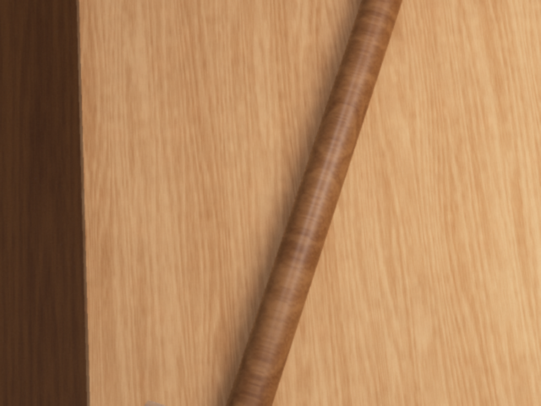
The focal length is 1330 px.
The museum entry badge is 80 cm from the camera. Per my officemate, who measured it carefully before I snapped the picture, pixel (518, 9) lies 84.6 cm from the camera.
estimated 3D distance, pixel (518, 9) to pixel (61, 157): 77 cm.
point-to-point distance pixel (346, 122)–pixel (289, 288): 10.9 cm.
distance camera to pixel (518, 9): 84.6 cm.
